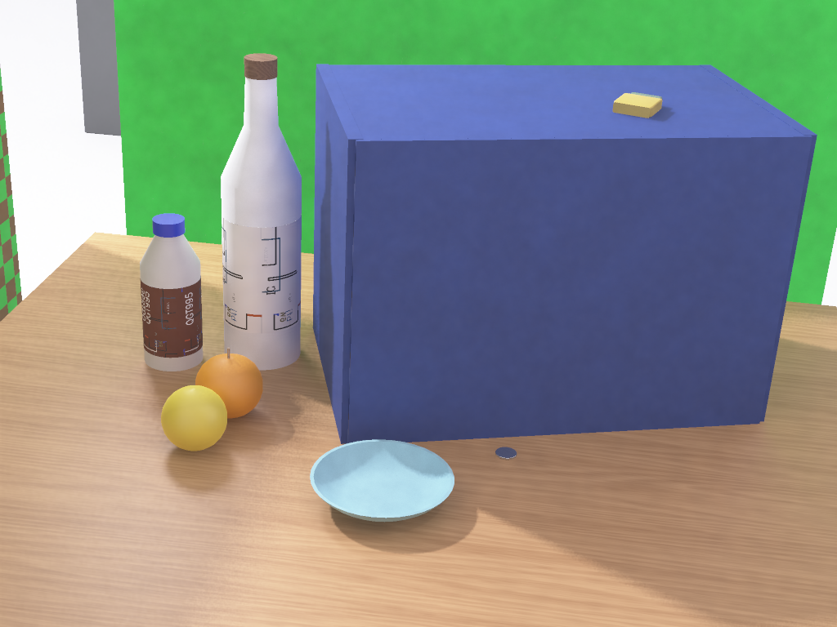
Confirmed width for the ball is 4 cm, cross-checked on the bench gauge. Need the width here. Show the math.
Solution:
Real size: about 4.0 cm (as stated)
There's nothing to calculate: the width is 4.0 cm.
